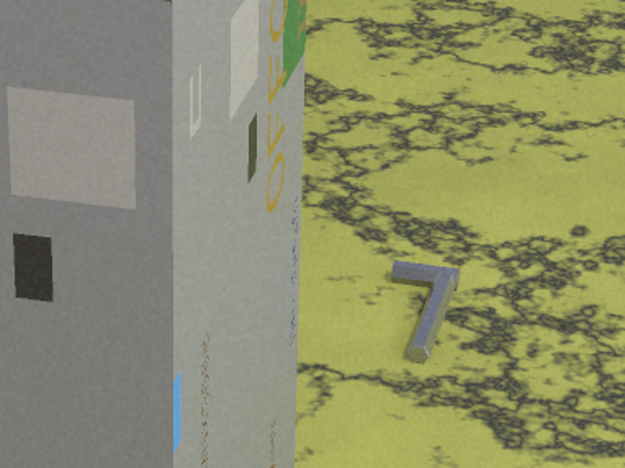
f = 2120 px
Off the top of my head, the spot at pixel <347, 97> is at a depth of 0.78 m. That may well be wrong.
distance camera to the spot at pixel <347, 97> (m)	0.659
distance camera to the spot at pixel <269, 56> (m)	0.388
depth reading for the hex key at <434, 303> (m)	0.532
